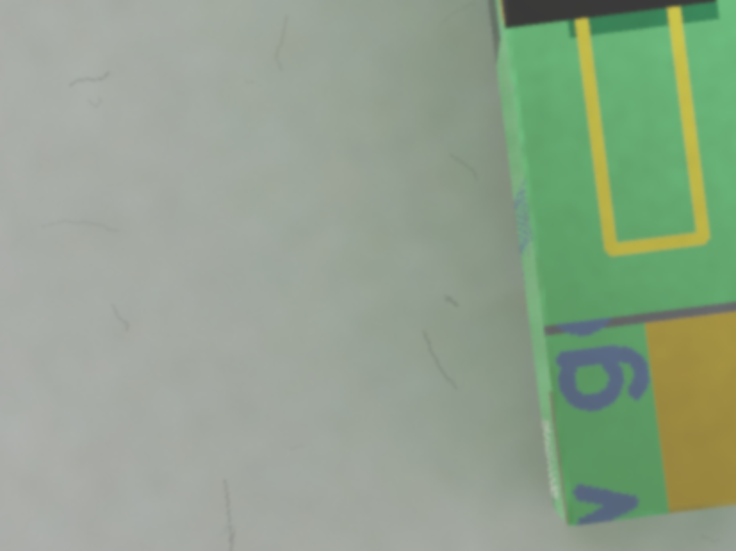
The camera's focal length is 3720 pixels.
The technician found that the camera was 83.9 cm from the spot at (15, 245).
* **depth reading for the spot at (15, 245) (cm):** 83.9
